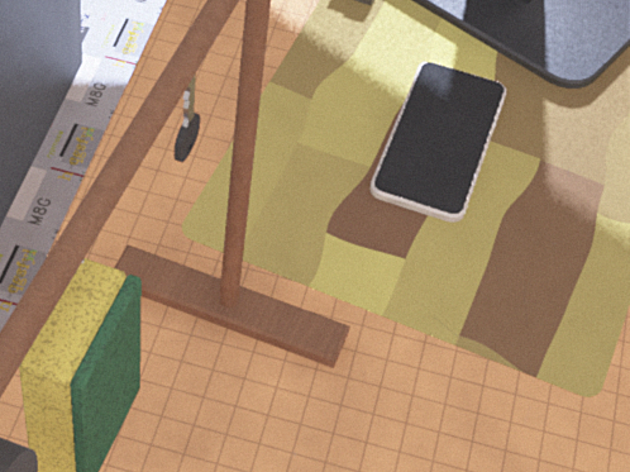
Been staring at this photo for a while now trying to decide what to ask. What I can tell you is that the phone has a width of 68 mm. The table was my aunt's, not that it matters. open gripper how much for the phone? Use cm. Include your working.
Real size = 6.8 cm (given)
Answer: 6.8 cm
